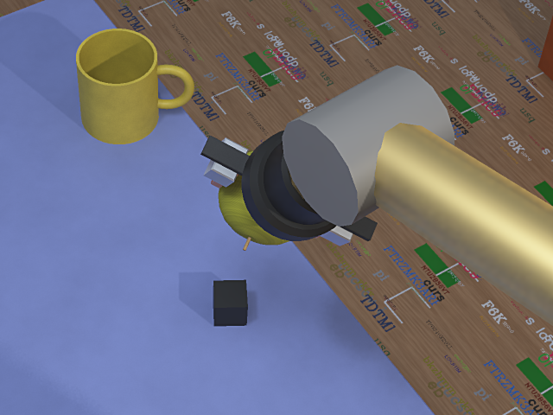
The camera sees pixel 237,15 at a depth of 248.1 centimeters.
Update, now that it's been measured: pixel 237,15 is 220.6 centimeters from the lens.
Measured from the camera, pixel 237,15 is 220.6 centimeters away.
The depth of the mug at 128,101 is 115.1 centimeters.
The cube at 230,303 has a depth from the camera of 105.7 centimeters.
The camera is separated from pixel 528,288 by 59.9 centimeters.
